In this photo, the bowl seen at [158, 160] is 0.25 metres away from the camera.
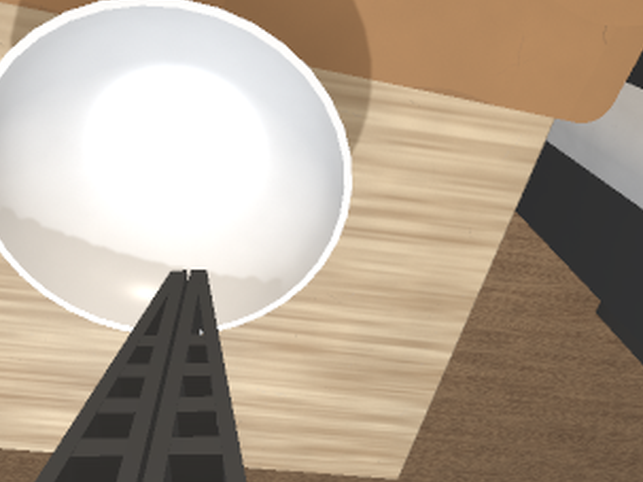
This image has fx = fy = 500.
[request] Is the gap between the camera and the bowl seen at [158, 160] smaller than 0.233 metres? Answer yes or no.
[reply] No.
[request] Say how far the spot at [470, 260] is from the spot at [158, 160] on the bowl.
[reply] 0.196 metres.
